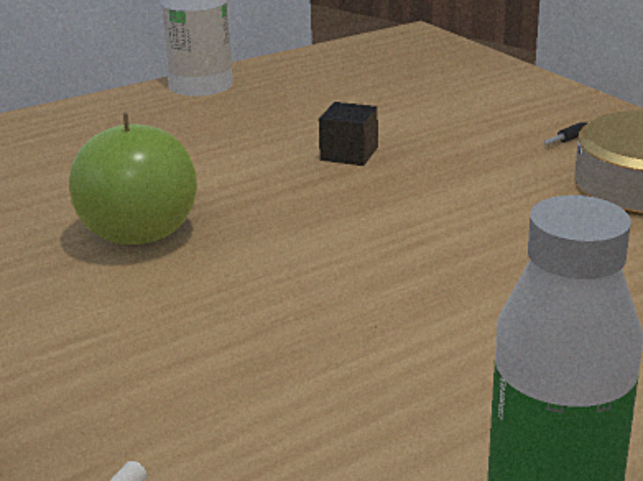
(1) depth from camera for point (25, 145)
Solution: Approx. 71 cm.
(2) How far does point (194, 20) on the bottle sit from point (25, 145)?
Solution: Approx. 15.1 cm.
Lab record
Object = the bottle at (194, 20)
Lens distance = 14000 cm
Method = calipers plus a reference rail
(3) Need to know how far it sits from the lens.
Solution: Roughly 75.6 cm. The 14000 cm figure must have the wrong number or unit.
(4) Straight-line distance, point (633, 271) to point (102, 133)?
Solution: Approx. 29.2 cm.
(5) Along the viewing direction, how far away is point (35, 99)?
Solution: Approx. 99.6 cm.
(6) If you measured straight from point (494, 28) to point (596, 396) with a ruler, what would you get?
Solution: Approx. 361.6 cm.
